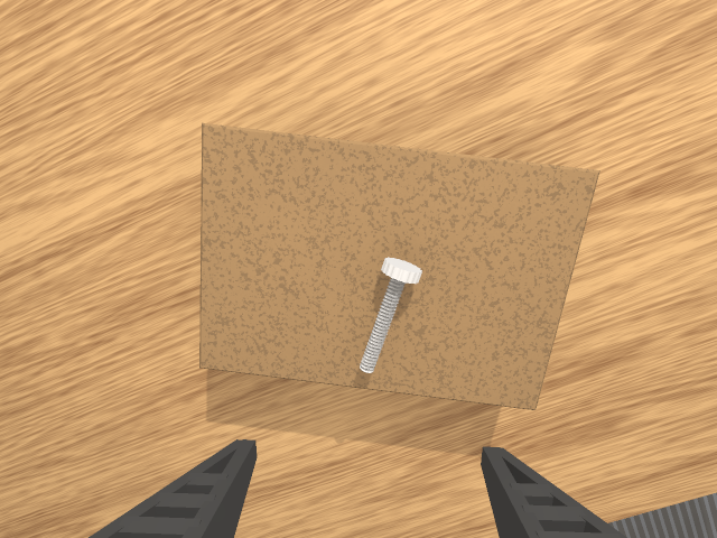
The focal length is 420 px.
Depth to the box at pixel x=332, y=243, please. 131 mm
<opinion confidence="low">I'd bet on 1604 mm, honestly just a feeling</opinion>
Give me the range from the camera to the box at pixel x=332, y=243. 131 mm
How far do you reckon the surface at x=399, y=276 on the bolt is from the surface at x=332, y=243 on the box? 25 mm
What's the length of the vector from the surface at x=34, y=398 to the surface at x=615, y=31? 269 mm
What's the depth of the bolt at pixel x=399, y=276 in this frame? 120 mm
